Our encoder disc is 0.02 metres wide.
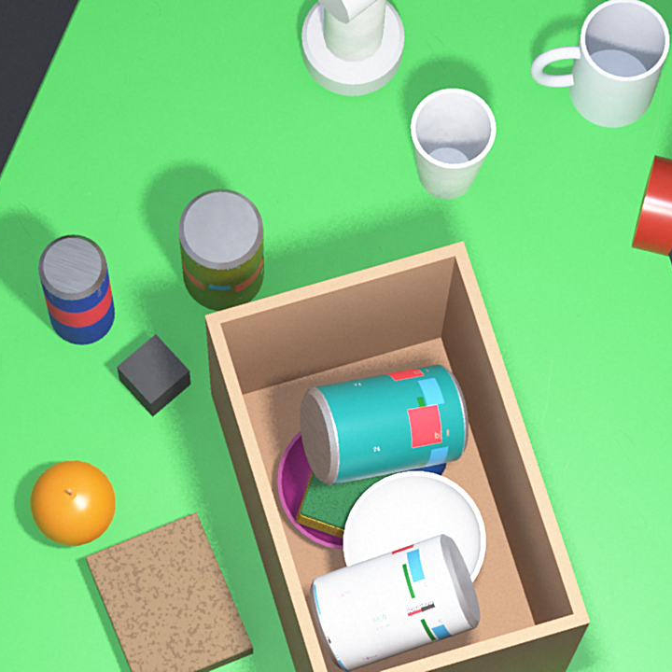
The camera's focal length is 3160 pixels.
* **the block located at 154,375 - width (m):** 0.05
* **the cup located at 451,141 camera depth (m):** 2.58
